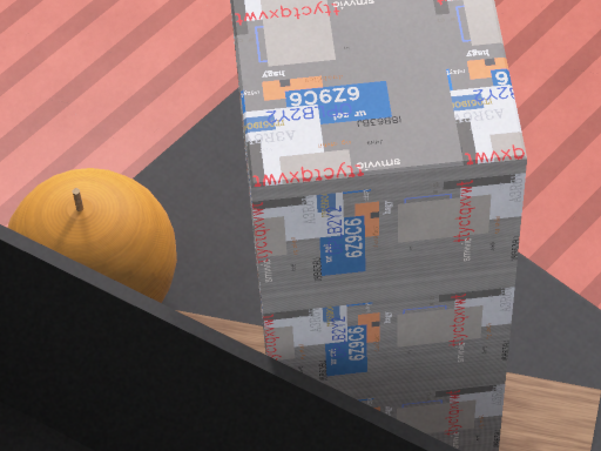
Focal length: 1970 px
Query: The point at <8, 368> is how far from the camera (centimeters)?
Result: 65.6cm
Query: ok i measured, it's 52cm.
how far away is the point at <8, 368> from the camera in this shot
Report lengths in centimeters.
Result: 52cm
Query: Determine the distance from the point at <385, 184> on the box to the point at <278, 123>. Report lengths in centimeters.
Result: 2.5cm
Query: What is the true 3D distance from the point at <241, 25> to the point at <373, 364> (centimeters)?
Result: 8.8cm
